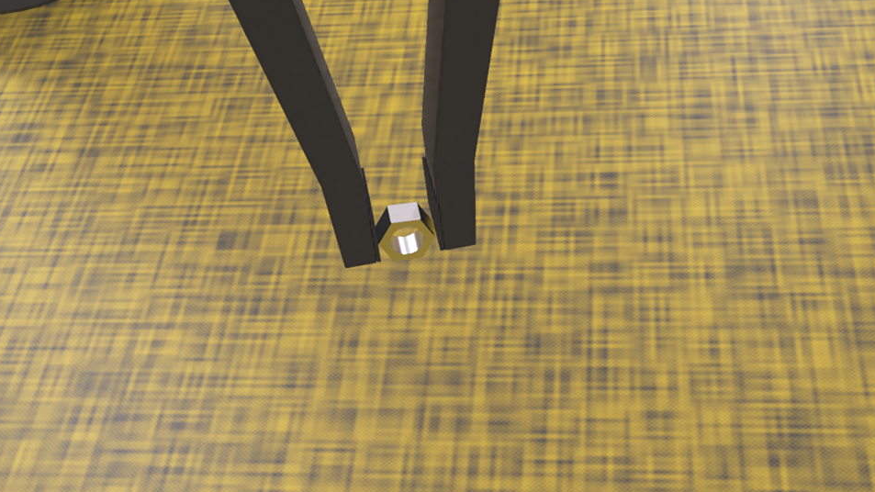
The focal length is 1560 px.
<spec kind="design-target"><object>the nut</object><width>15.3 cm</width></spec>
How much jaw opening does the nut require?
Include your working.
Distance from the camera ≈ 38.7 cm
Edges: (376, 235), (434, 227)
Span in the image = √((434 − 376)² + (235 − 227)²) = 59 px
Real span = distance from the camera × span in the image / focal length = 38.7 × 59 / 1560 = 1.5 cm
